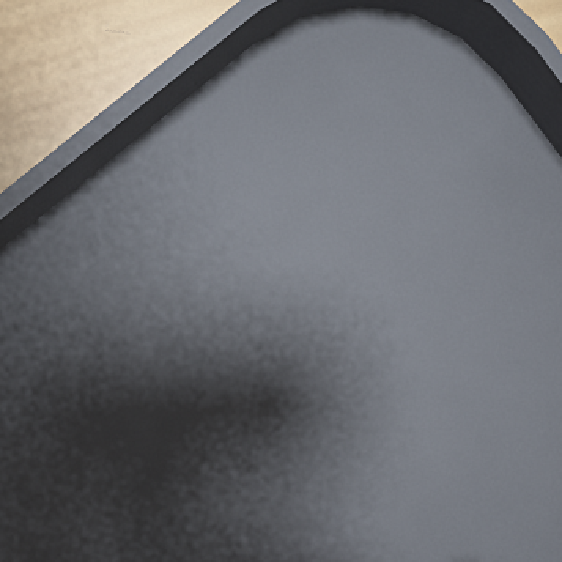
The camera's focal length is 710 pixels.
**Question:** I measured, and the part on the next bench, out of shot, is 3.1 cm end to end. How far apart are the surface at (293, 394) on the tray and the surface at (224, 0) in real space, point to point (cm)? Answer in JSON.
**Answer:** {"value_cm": 10.6}

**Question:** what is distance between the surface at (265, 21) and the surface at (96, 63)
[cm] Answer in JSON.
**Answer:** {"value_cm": 4.6}

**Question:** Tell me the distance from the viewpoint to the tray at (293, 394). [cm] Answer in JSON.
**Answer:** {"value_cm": 18.9}

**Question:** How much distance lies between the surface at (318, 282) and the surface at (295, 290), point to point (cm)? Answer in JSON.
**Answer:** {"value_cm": 0.7}

